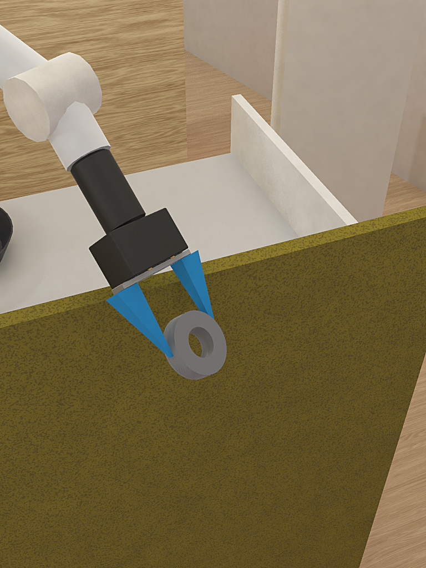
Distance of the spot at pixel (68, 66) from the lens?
Around 0.662 m
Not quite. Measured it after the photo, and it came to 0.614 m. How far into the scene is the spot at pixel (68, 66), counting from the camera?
0.614 m
